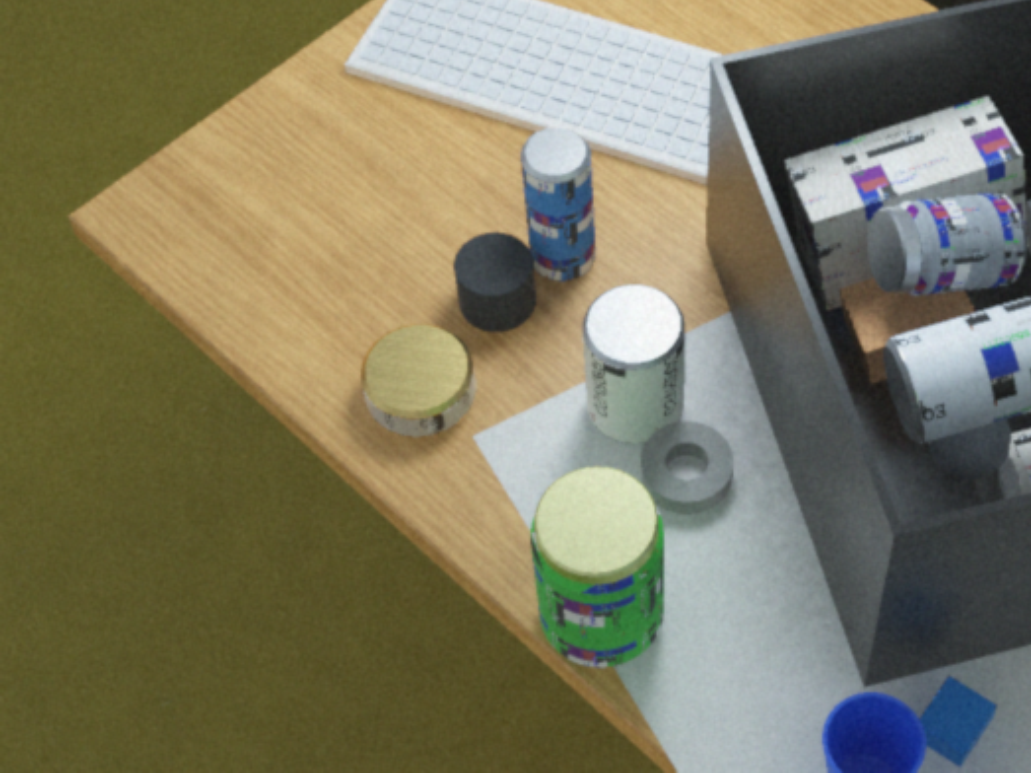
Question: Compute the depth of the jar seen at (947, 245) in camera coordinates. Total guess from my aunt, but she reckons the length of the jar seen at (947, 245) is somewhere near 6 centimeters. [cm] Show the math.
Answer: True size ≈ 11.3 cm
Opposite edges: (868, 253), (1026, 235)
Apparent size = √((1026 - 868)² + (253 - 235)²) = 159 px
Focal length ≈ 1970 px
Distance = focal length × true size / apparent size = 1970 × 11.3 / 159 = 140.0 cm
